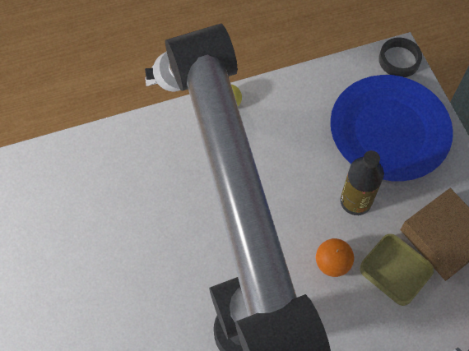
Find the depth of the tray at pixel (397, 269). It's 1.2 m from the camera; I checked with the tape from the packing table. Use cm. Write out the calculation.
Depth ≈ 120.0 cm, as given
No estimate is needed, so the answer is 120.0 cm.
